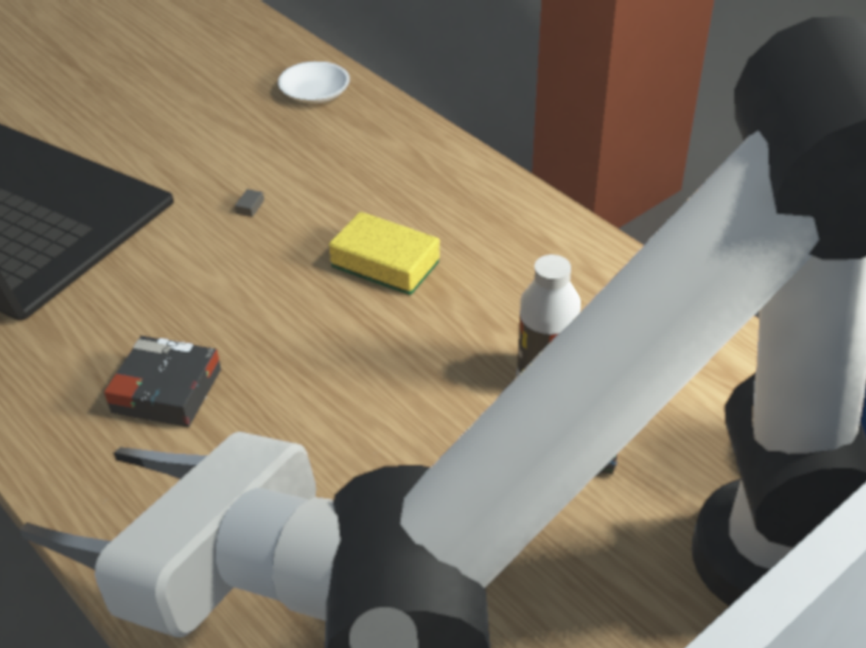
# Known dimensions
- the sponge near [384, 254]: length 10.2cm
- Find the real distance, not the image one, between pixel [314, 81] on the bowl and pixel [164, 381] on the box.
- It comes to 53.6cm.
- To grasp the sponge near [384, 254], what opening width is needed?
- 6.4cm wide.
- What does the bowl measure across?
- 8.2cm wide.
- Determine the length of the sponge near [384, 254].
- The answer is 10.2cm.
